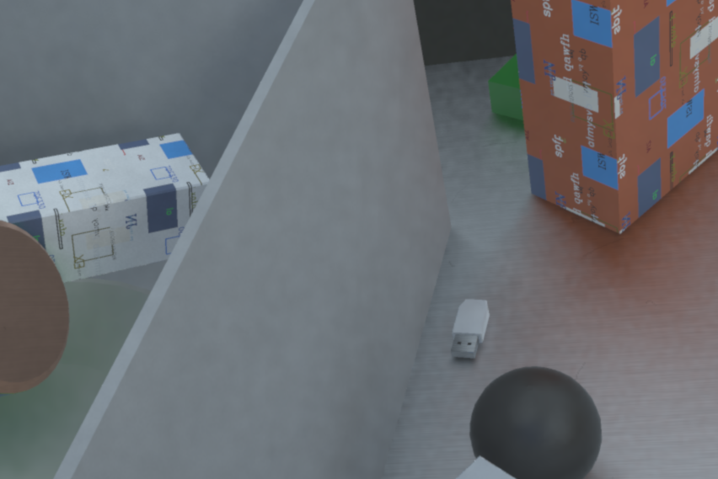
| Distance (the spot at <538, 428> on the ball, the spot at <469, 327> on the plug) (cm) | 11.8 |
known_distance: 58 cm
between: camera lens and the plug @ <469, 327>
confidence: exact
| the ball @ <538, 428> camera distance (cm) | 46.8 |
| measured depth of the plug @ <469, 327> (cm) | 58 |
